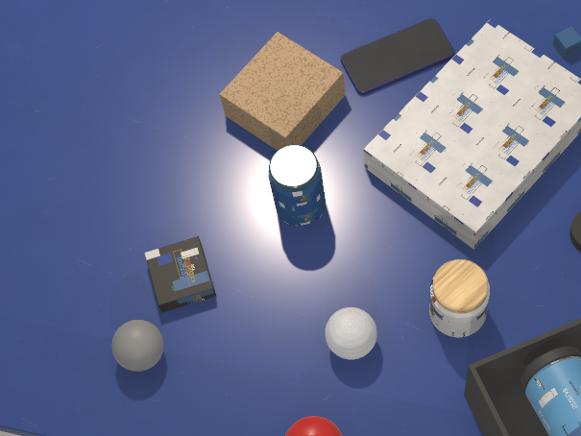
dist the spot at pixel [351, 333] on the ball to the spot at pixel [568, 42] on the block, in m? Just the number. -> 0.54
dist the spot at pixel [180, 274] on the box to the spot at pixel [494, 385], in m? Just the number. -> 0.44
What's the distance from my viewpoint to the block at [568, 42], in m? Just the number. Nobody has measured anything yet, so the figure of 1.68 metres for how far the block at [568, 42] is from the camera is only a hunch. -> 1.64
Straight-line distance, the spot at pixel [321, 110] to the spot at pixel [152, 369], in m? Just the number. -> 0.43
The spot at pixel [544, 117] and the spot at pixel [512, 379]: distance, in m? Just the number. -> 0.36
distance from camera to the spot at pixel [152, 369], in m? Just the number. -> 1.52
